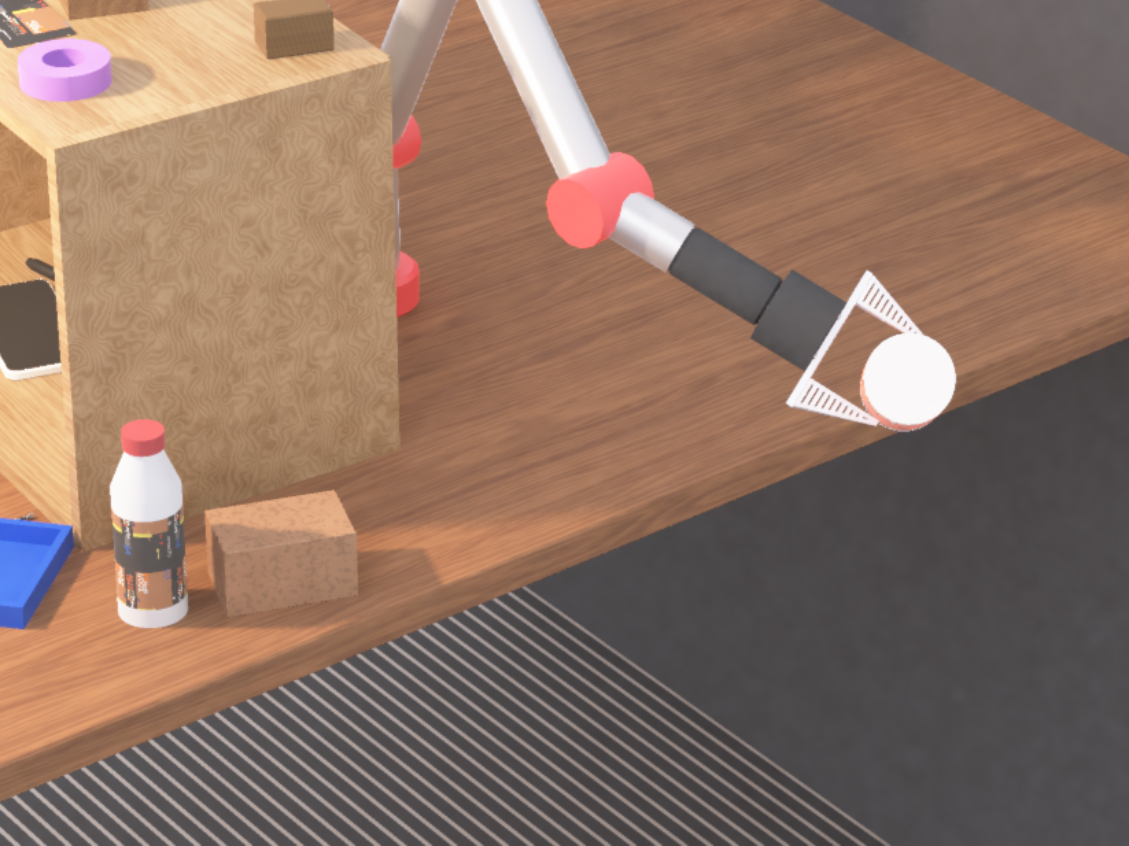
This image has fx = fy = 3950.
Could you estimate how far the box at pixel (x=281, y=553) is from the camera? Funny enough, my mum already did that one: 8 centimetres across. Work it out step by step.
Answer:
Real size = 8.0 cm, as given
Endpoints: (208, 565), (355, 540)
Size in the image = sqrt((355 - 208)^2 + (565 - 540)^2) = 149 px
Distance = focal length * real size / size in the image = 3950 * 8.0 / 149 = 212.1 cm
